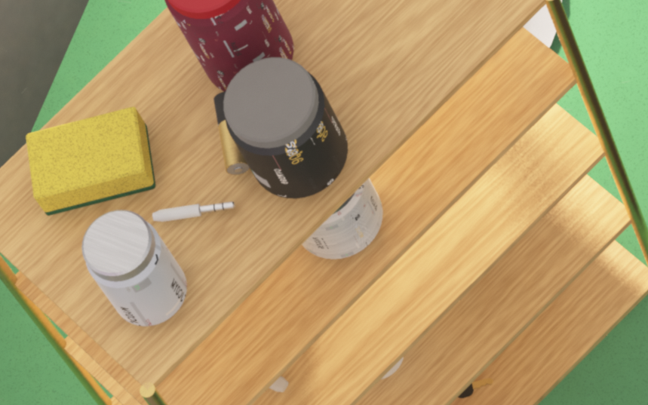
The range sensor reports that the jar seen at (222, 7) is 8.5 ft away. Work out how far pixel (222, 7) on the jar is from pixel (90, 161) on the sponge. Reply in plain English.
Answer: It comes to 0.6 ft.
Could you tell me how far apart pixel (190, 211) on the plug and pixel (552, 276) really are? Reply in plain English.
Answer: I get 1.5 ft.
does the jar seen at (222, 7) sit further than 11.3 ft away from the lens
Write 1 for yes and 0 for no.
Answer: 0
